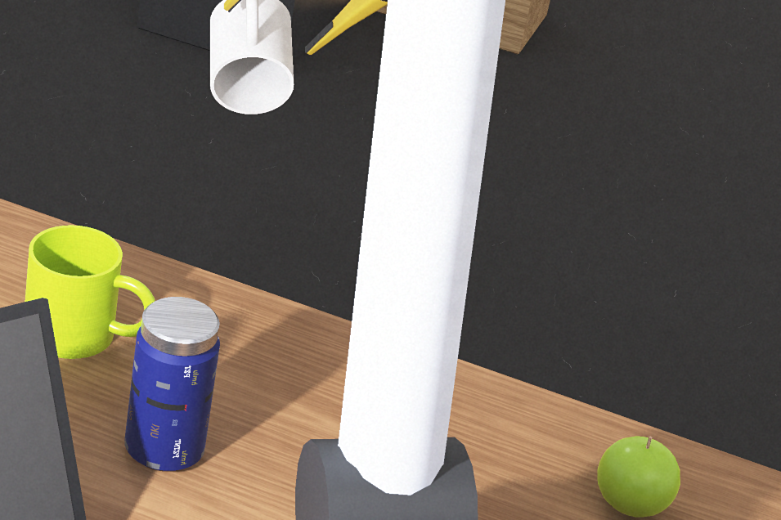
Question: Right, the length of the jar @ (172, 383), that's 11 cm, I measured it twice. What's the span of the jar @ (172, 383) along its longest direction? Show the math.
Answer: Actual size = 11.0 cm, as given
Answer: 11.0 cm
